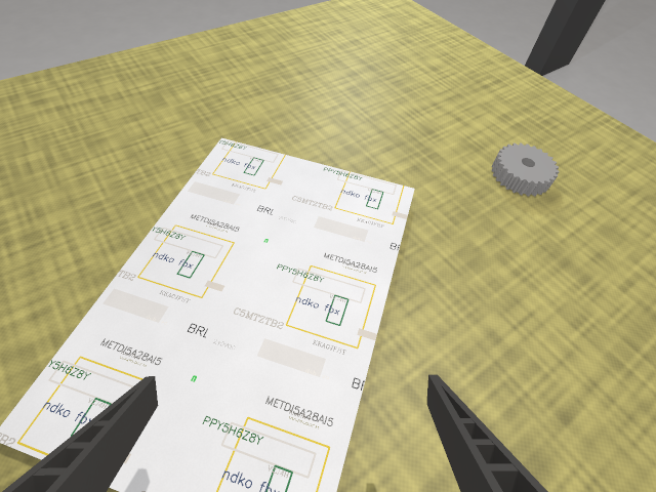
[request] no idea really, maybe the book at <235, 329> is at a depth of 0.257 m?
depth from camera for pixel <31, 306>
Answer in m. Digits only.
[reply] 0.218
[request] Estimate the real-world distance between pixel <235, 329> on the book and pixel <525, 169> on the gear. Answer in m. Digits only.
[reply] 0.235
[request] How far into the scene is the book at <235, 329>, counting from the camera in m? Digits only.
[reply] 0.206
